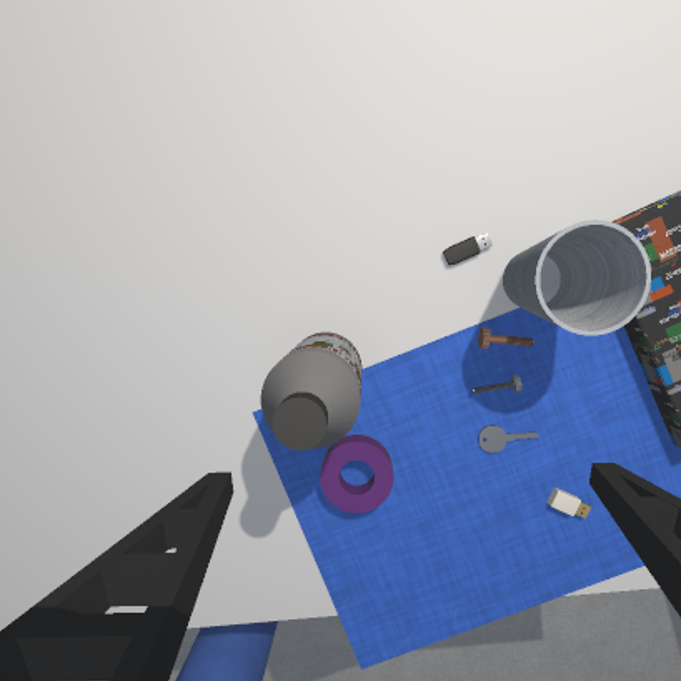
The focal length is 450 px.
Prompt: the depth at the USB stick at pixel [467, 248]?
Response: 38.9 cm

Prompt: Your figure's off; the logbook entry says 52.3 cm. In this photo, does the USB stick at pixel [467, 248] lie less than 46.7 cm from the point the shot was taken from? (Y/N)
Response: N

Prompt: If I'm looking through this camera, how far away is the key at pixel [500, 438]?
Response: 55.5 cm

